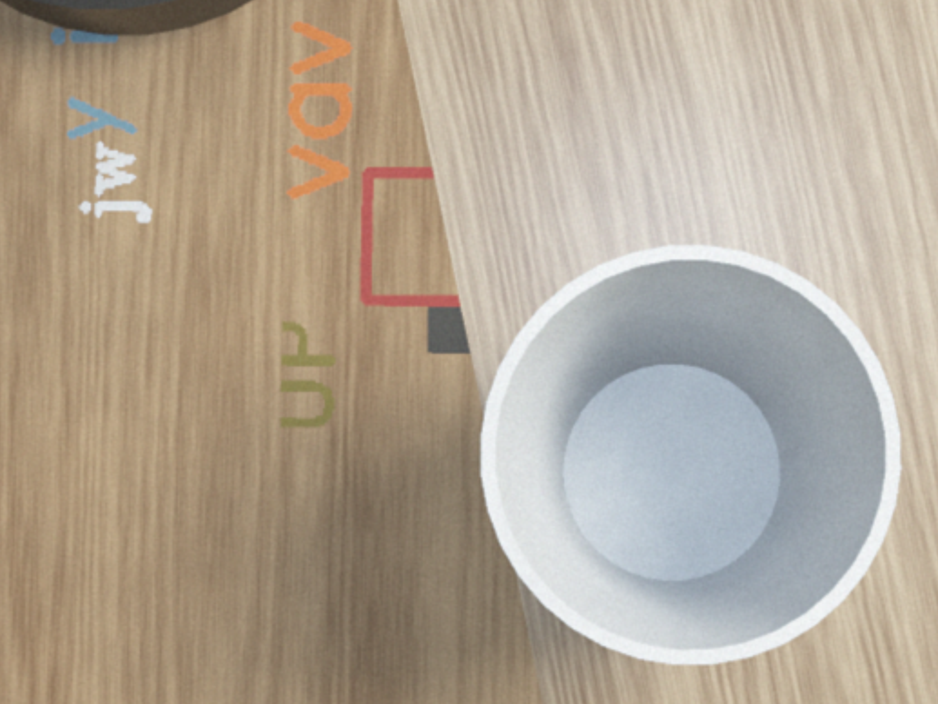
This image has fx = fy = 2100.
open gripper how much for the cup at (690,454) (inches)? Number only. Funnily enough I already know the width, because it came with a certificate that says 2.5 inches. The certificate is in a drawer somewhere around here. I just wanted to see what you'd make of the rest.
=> 2.5
